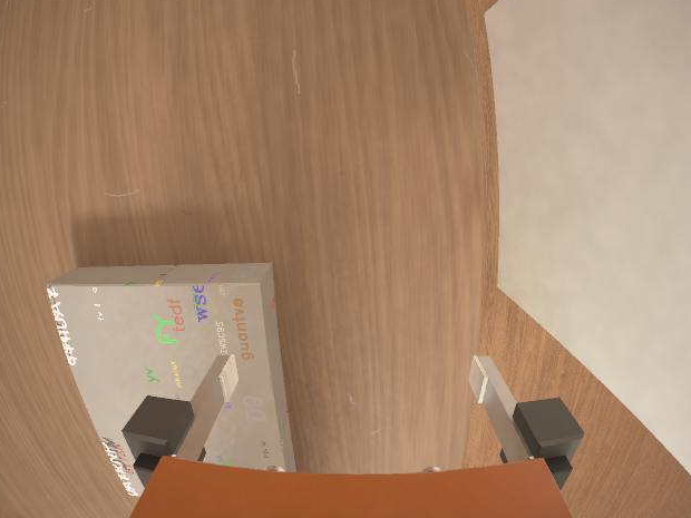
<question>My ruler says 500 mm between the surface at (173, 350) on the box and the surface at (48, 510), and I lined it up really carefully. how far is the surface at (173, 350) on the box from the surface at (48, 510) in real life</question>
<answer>500 mm</answer>
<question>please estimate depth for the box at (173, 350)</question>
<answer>202 mm</answer>
